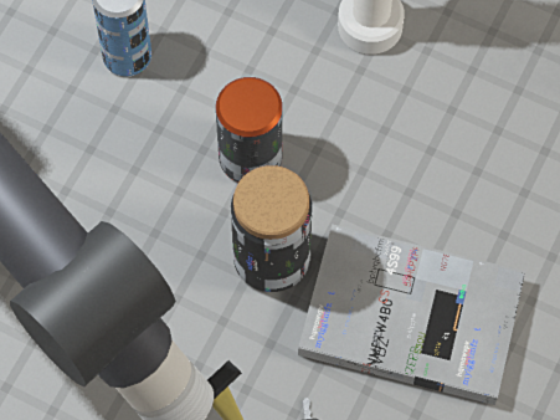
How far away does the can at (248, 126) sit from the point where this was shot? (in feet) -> Roughly 5.9 ft.
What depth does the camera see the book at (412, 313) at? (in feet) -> About 5.9 ft.
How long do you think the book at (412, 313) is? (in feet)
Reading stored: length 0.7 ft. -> 0.7 ft.
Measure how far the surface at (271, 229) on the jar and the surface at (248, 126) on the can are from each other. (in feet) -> It comes to 0.4 ft.
